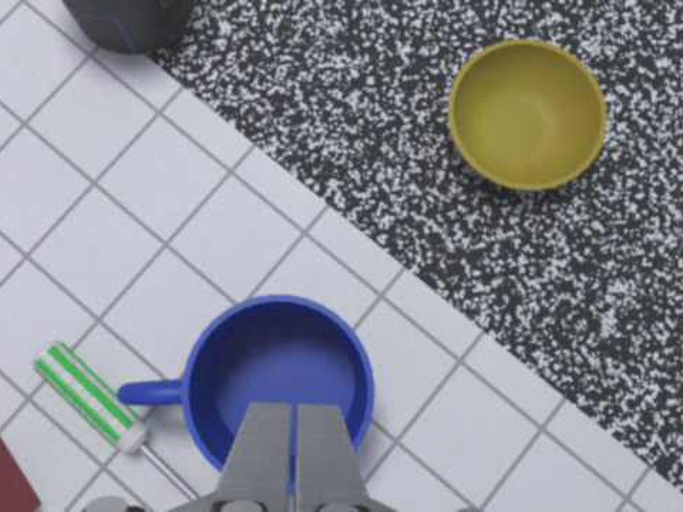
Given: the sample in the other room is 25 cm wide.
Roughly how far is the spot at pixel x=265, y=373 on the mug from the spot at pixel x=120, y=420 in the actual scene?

Straight line: 8 cm.

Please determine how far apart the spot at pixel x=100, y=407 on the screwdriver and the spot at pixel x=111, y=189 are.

12 cm

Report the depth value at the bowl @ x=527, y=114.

37 cm from the camera.

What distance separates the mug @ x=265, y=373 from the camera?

Around 33 cm.

